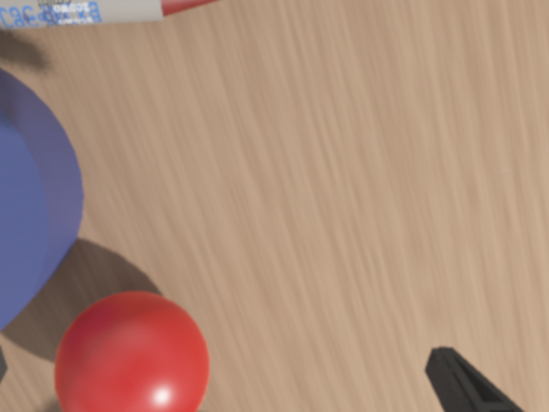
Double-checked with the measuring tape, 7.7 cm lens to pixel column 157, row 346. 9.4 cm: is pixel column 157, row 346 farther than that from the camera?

no

